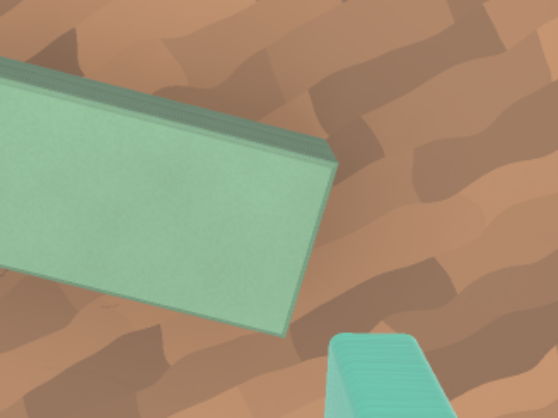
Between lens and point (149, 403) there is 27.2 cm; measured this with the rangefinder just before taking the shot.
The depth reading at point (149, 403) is 27.2 cm.
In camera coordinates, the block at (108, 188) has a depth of 22.8 cm.
